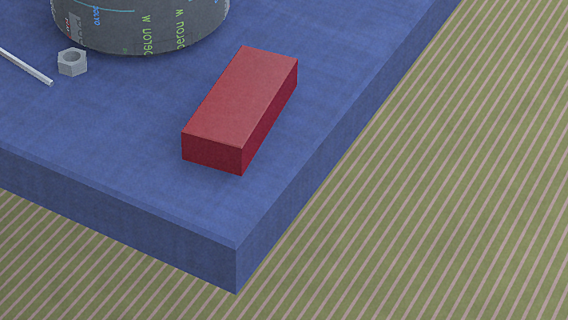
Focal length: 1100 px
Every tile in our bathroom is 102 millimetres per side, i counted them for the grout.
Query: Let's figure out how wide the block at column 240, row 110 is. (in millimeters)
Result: Something like 31 millimetres.
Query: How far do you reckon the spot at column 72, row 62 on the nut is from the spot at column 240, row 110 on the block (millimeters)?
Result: roughly 91 millimetres
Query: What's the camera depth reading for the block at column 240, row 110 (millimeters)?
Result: About 467 millimetres.
